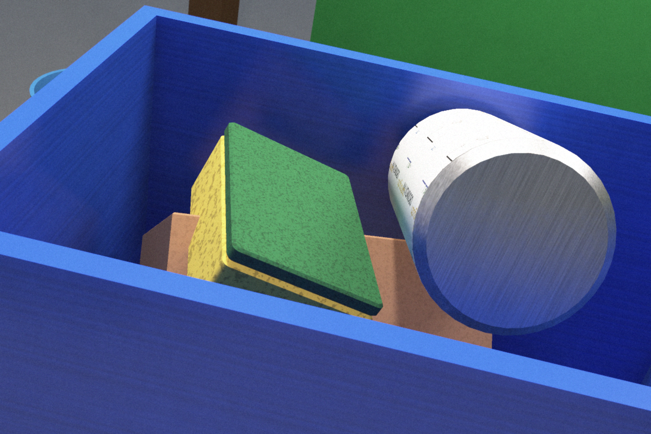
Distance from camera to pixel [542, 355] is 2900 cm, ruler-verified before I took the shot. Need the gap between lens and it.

Roughly 43.7 cm. The 2900 cm figure must have the wrong number or unit.

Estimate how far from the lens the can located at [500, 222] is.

around 25.4 cm

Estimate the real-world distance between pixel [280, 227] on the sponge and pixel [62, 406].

around 9.6 cm

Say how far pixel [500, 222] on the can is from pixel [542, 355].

around 20.7 cm

